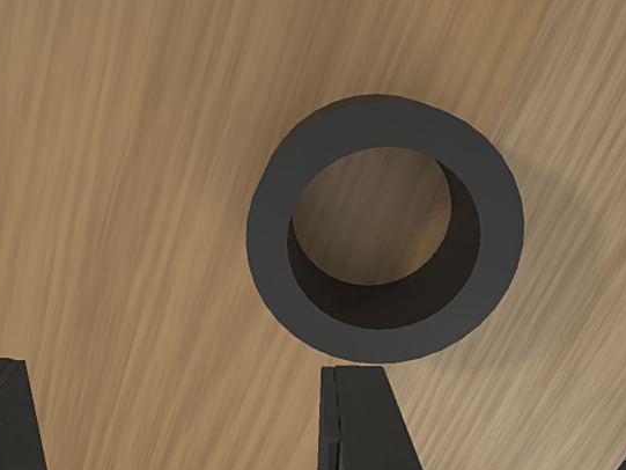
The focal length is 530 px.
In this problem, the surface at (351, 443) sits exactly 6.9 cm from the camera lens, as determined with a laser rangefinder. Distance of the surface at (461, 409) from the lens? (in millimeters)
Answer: 324 mm.
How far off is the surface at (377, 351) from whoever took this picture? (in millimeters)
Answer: 252 mm.
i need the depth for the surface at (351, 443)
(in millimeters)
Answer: 69 mm.
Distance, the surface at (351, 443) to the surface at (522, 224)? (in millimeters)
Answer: 188 mm.
